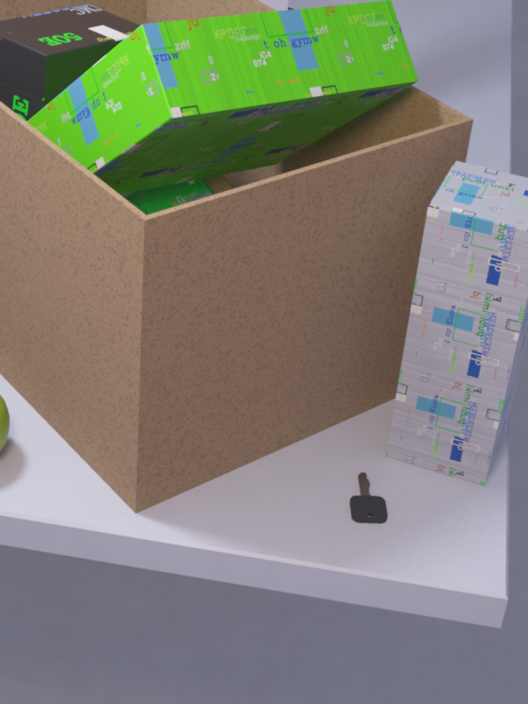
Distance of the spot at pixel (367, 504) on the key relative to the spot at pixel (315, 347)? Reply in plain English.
Straight-line distance, the spot at pixel (367, 504) on the key to the spot at pixel (315, 347): 11 cm.
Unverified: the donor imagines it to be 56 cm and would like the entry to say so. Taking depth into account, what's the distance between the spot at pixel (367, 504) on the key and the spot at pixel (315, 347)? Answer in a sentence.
Between the spot at pixel (367, 504) on the key and the spot at pixel (315, 347), the distance is 11 cm.
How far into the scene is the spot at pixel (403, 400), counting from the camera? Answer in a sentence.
Measured from the camera, the spot at pixel (403, 400) is 91 cm away.
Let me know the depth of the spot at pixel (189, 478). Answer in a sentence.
Along the camera's viewing axis, the spot at pixel (189, 478) is 89 cm out.
